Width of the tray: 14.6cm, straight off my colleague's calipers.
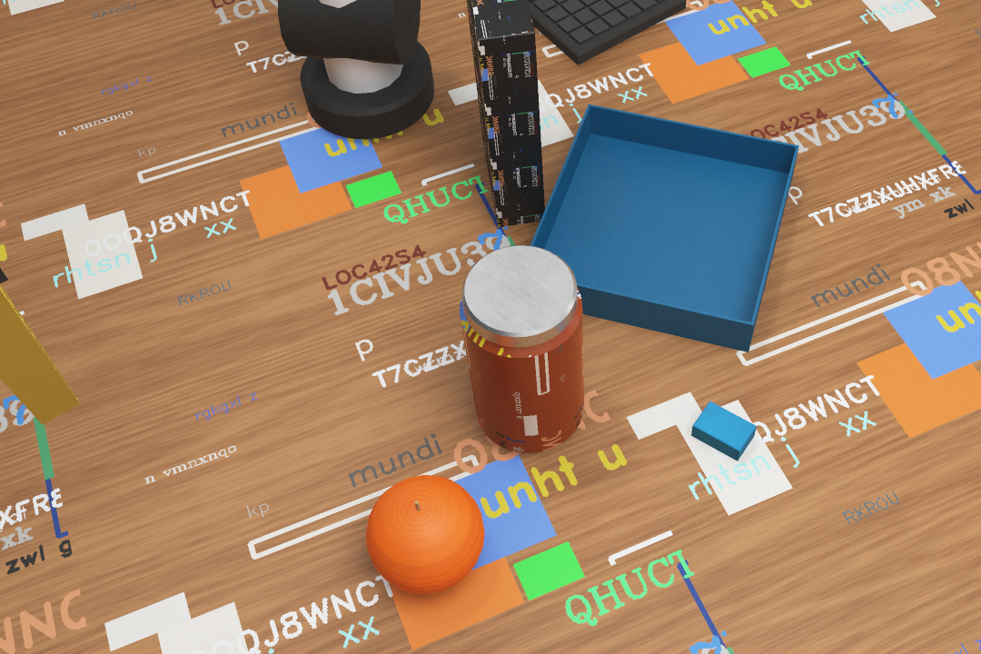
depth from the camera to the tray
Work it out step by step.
True size = 14.6 cm (from the question)
Edge pixels: (550, 197), (773, 249)
Apparent size = √((773 − 550)² + (249 − 197)²) = 229 px
Focal length ≈ 1140 px
Depth = focal length × true size / apparent size = 1140 × 14.6 / 229 = 72.7 cm
